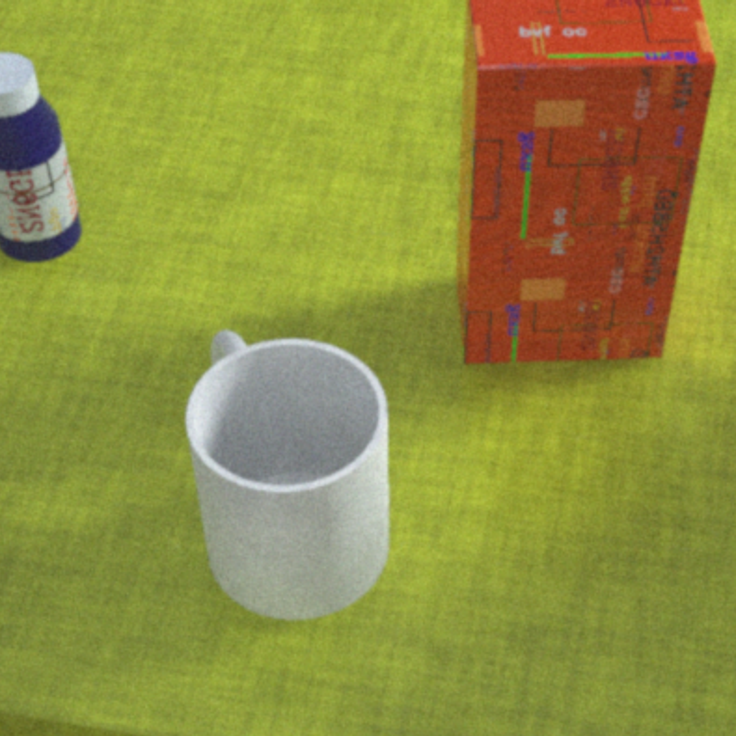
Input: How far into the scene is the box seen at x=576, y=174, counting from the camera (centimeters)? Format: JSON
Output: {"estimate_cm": 66.9}
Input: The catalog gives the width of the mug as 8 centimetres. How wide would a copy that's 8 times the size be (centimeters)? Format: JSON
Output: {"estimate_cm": 64}
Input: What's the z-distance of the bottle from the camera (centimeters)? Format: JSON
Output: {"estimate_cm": 80.4}
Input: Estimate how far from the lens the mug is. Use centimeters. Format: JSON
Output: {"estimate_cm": 74.6}
